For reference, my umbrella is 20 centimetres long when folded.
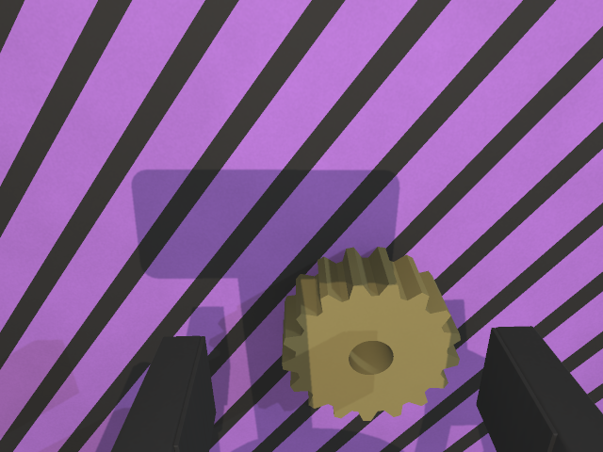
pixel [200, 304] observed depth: 14.9 centimetres
